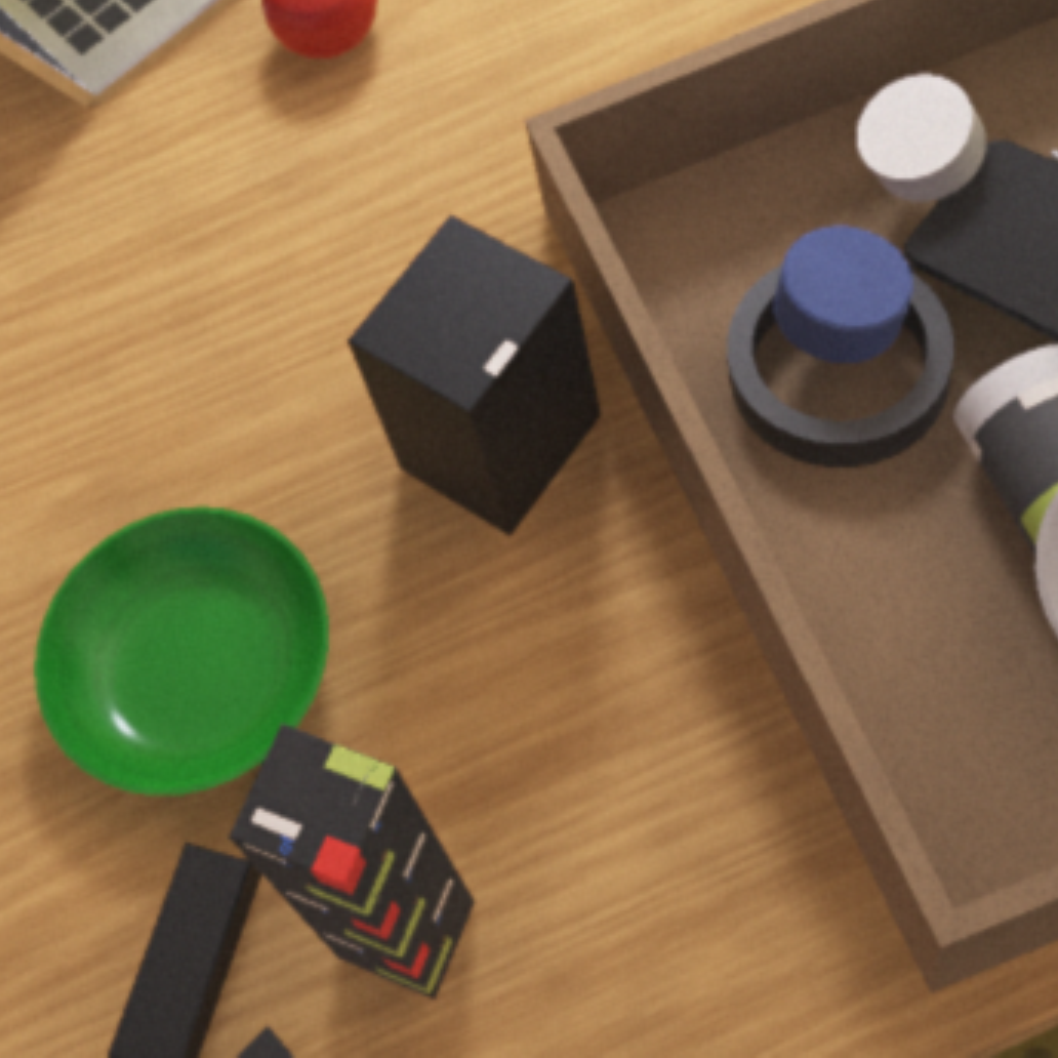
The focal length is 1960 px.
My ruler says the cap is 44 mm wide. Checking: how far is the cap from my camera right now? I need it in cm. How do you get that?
True size ≈ 4.4 cm (given)
Edge pixels: (873, 168), (970, 109)
Size in pixels = √((970 − 873)² + (168 − 109)²) = 114 px
Depth = focal length × true size ÷ size in pixels = 1960 × 4.4 ÷ 114 = 75.6 cm
